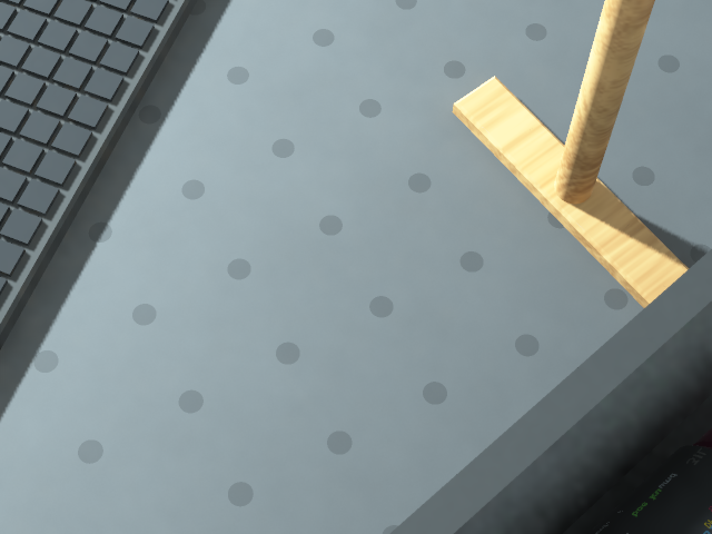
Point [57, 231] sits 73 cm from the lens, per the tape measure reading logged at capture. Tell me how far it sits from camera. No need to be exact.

73 cm

